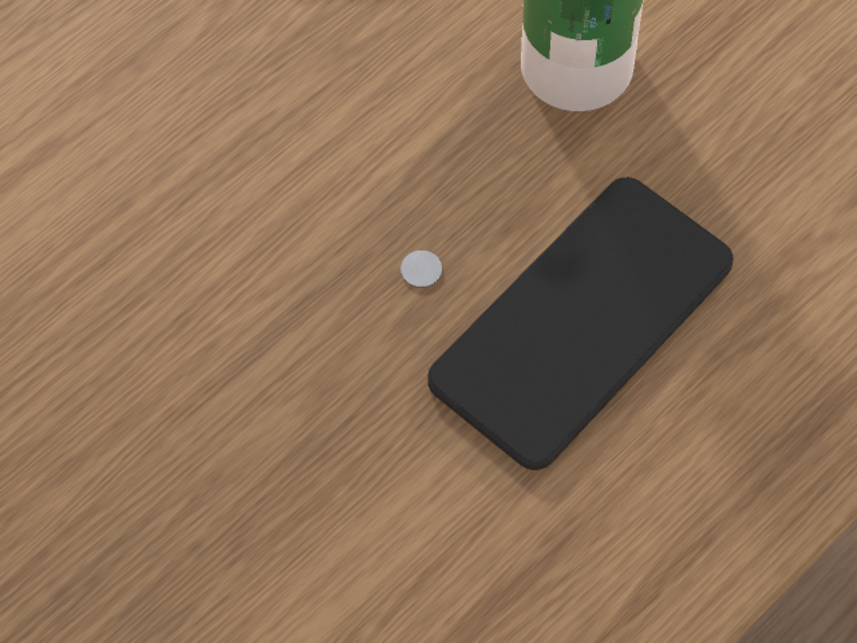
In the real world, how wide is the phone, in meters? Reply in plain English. Edge to edge, the phone spans 0.076 metres.
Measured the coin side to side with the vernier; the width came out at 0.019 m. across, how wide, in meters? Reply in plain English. The width of the coin is 0.019 metres.
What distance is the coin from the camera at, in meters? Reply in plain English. Relative to the camera, the coin sits at a depth of 0.944 metres.
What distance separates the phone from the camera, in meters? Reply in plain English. The range from the camera to the phone is 0.924 metres.
